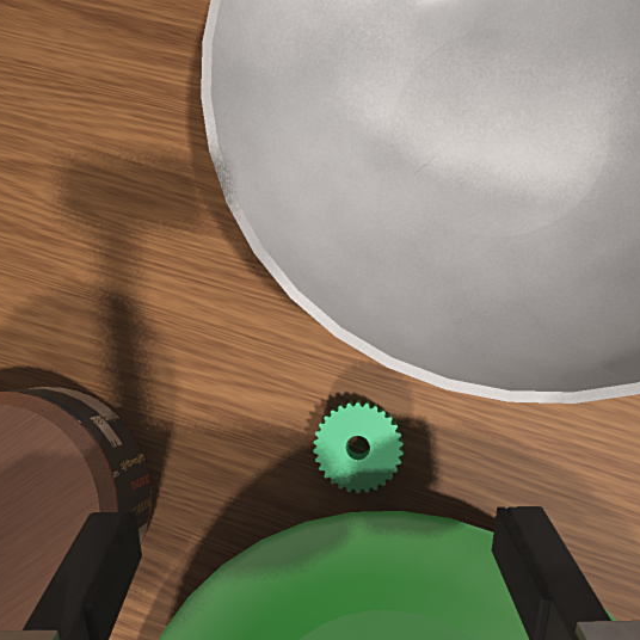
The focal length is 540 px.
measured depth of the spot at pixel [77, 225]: 22 centimetres
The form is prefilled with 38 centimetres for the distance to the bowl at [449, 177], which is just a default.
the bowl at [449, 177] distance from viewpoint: 20 centimetres
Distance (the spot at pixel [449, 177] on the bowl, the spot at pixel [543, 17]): 7 centimetres
